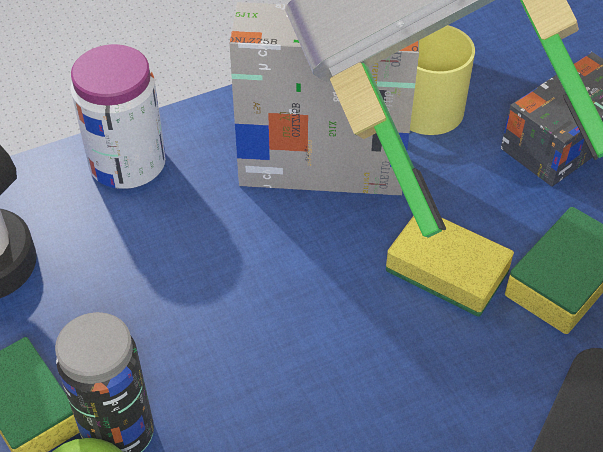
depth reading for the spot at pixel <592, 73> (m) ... 1.05
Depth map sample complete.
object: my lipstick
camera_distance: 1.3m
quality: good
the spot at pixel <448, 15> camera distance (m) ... 0.55
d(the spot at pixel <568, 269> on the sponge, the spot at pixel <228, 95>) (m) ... 0.42
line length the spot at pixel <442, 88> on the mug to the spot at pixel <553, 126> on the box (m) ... 0.12
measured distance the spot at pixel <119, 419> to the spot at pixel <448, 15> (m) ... 0.42
